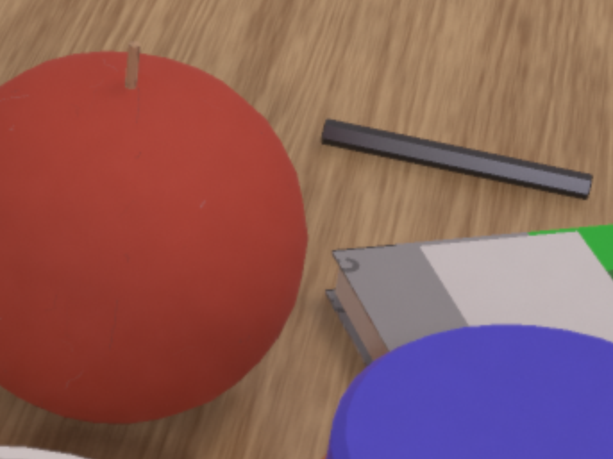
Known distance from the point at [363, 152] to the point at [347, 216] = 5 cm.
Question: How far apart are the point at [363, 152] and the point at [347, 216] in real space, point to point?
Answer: 5 cm.

